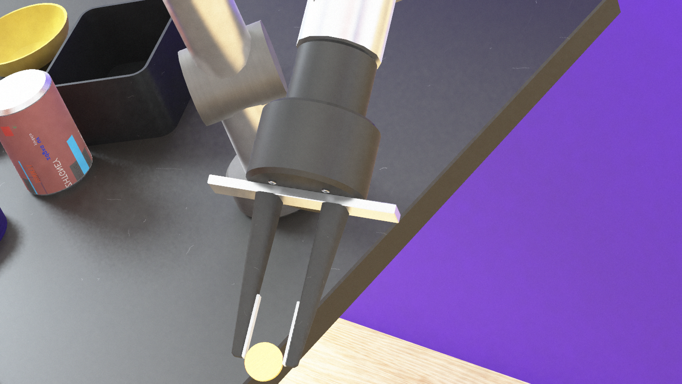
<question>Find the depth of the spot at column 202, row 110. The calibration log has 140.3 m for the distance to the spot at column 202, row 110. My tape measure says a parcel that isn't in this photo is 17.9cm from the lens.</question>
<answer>About 140.3cm, going by the photo. Is 140.3 m a typo?</answer>
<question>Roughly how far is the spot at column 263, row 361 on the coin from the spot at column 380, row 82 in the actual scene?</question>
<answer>67.4cm</answer>
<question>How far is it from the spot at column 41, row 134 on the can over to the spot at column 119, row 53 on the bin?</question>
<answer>22.3cm</answer>
